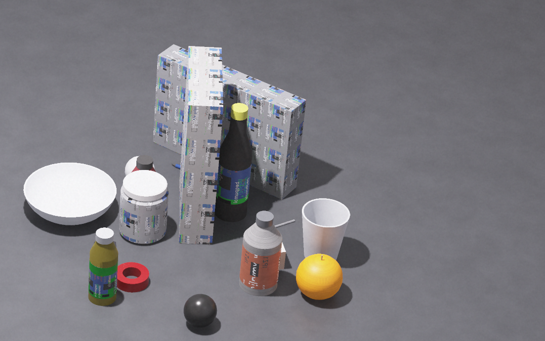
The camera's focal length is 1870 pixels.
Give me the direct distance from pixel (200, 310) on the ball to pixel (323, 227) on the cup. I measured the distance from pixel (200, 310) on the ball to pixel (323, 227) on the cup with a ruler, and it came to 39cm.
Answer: A straight line from pixel (200, 310) on the ball to pixel (323, 227) on the cup would be 39cm long.
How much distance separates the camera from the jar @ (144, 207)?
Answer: The camera depth at the jar @ (144, 207) is 449cm.
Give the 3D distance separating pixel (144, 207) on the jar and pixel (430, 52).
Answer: From pixel (144, 207) on the jar to pixel (430, 52) it is 127cm.
